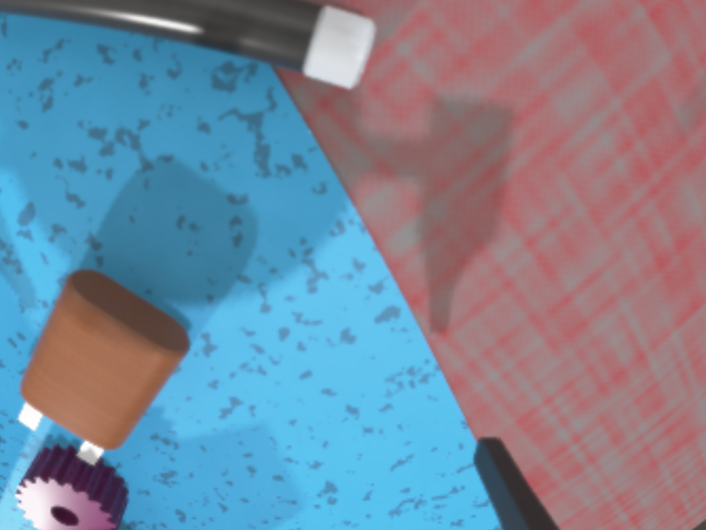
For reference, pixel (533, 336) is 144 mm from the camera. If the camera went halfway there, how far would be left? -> 72 mm.
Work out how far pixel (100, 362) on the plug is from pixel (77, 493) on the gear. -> 57 mm.
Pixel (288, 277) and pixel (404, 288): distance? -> 31 mm.
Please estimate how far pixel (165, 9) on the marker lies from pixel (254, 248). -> 62 mm.
